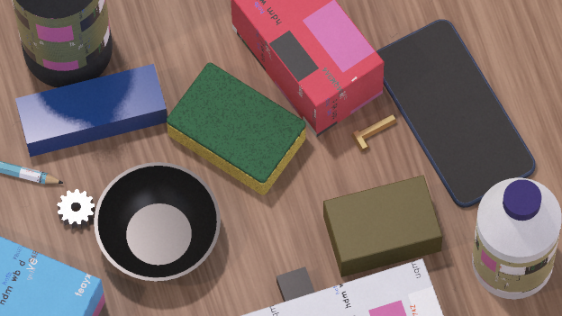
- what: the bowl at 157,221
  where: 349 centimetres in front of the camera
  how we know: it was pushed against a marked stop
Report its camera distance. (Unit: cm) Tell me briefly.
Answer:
349 centimetres.
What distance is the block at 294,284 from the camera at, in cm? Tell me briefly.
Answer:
345 centimetres.
